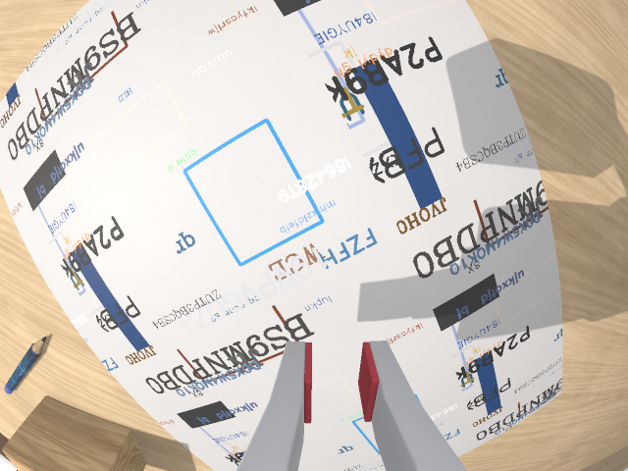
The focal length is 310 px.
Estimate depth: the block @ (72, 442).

10.2 cm

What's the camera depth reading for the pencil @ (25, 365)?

10.9 cm

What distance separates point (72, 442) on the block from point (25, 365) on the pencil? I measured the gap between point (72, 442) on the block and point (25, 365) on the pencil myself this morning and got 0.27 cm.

0.27 cm can't be right. It looks like about 5.2 cm.

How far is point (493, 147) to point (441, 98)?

2.6 cm

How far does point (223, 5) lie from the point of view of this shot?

7.8 cm

